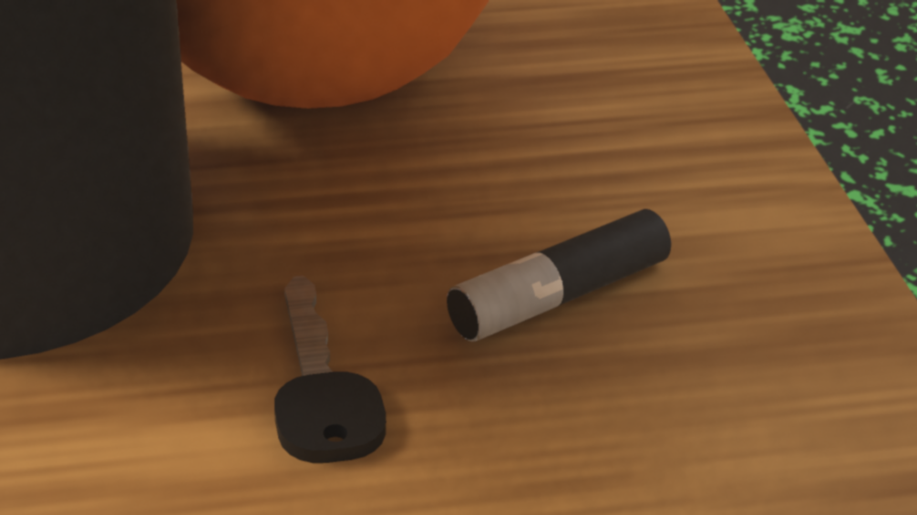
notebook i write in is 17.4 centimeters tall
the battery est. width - 1 centimeter
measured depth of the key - 25.2 centimeters
